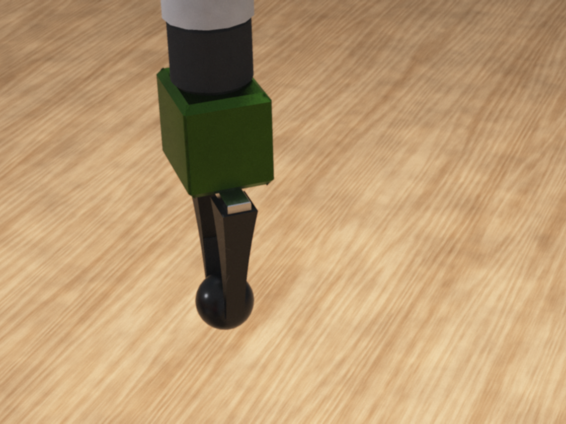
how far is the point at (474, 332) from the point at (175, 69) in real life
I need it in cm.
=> 46.7
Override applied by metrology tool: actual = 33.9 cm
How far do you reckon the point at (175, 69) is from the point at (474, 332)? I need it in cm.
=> 33.9
